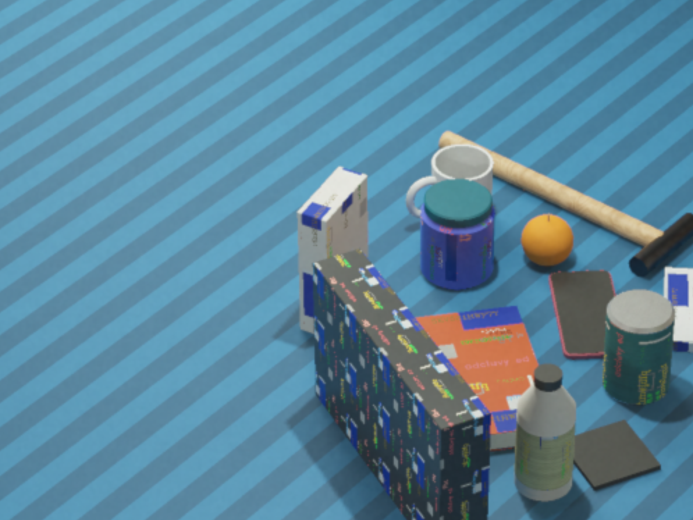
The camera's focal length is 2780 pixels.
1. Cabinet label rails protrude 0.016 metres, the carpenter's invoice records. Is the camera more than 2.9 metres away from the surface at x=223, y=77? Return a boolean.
true
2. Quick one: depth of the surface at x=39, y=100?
3.51 metres
